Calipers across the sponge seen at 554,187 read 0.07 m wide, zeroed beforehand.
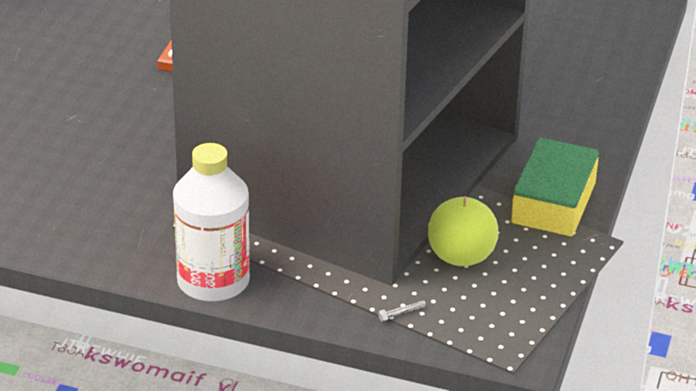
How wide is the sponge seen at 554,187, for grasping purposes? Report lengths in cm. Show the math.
True size: about 7.0 cm (your figure)
Answer: 7.0 cm
